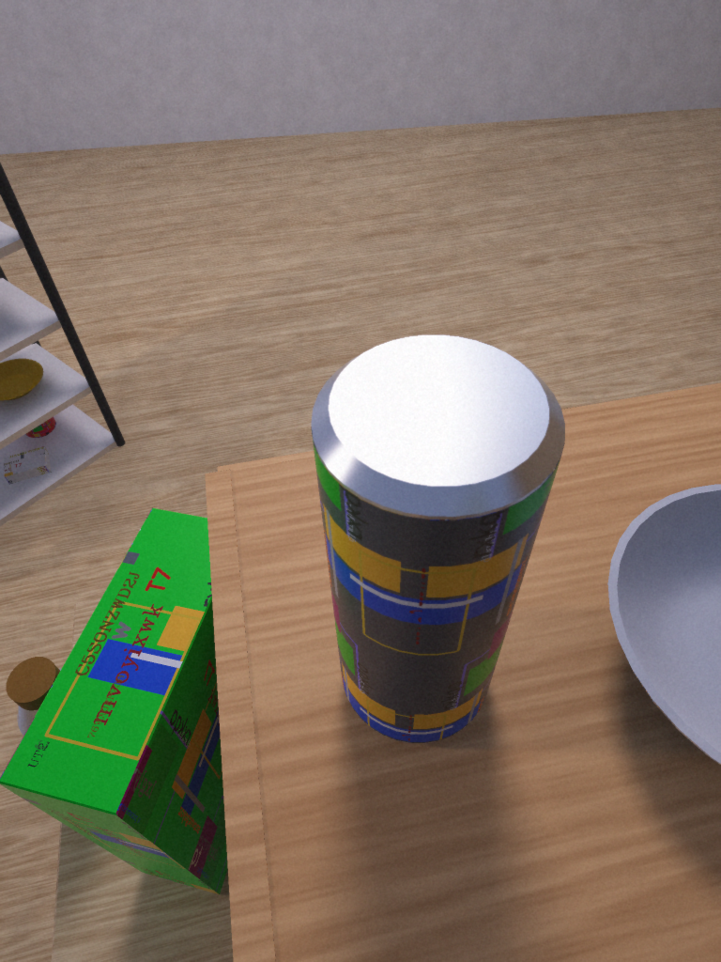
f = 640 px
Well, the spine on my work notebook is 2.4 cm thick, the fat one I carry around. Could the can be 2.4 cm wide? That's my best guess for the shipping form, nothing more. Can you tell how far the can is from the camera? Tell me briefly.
The range from the camera to the can is 11.9 cm.

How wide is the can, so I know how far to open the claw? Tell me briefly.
The width across the can works out to 5 cm.

